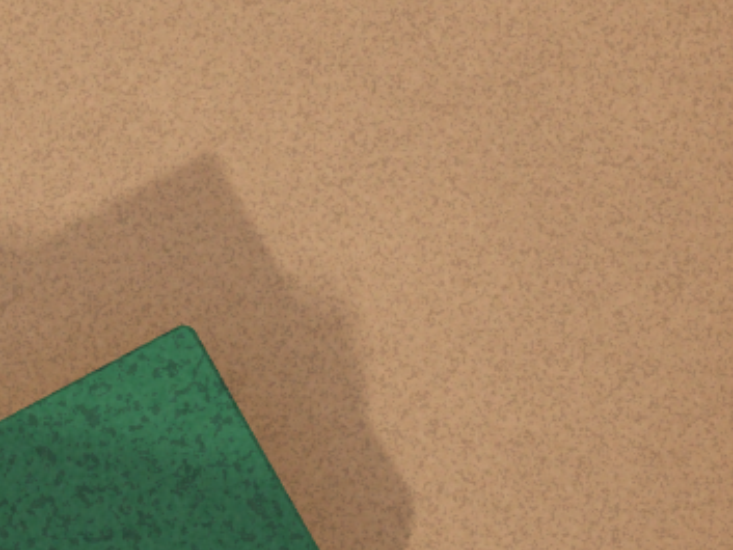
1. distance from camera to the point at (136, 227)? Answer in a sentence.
In camera coordinates, the point at (136, 227) has a depth of 59.3 cm.
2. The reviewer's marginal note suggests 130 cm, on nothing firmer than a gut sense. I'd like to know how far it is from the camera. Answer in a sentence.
The point at (136, 227) has a depth from the camera of 59.3 cm.
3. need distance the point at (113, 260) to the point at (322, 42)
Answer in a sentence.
A string stretched from the point at (113, 260) to the point at (322, 42) would measure 7.4 cm.
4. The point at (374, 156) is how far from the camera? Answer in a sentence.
The distance between the lens and the point at (374, 156) is 60 cm.
